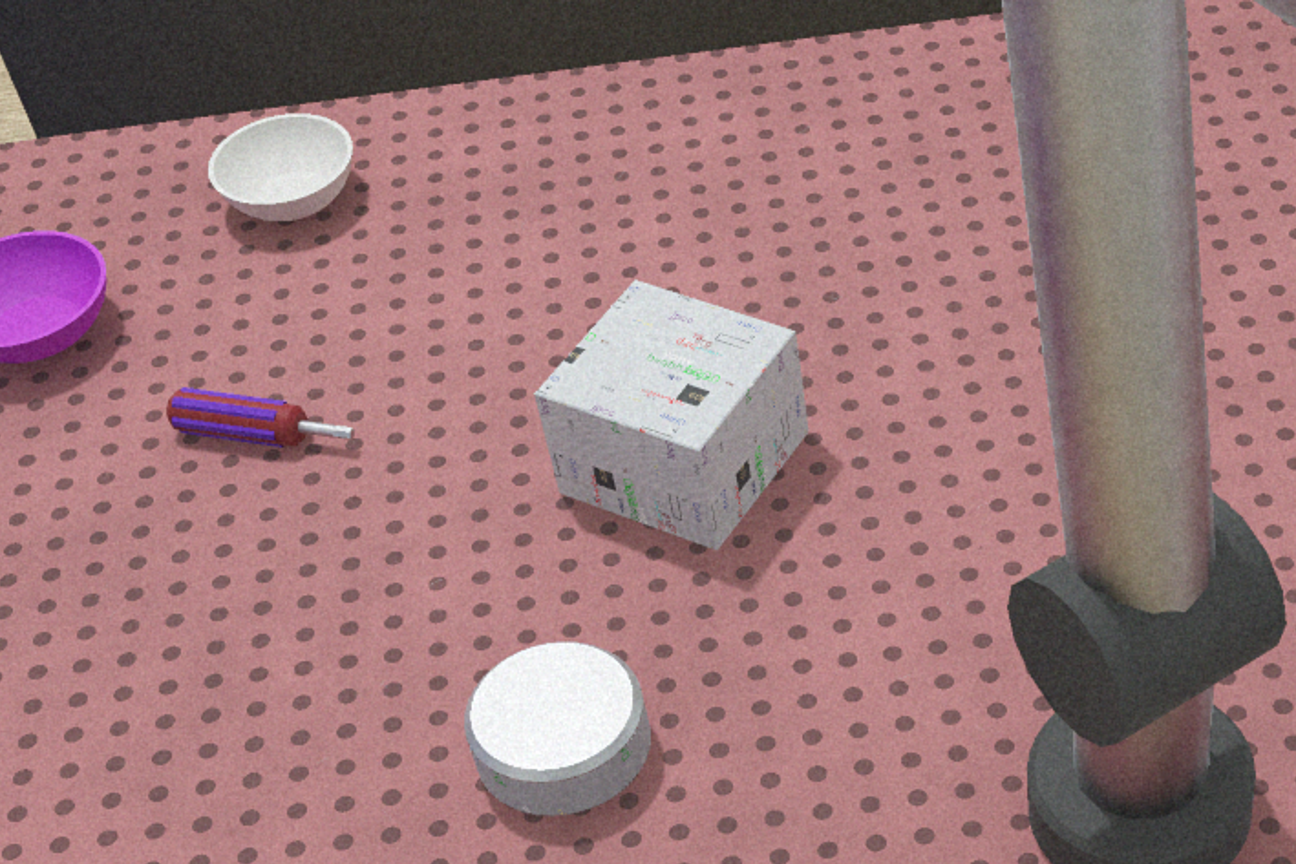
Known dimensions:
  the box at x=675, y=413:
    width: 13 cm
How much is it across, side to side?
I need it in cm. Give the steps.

Actual size = 13.0 cm (your figure)
Answer: 13.0 cm
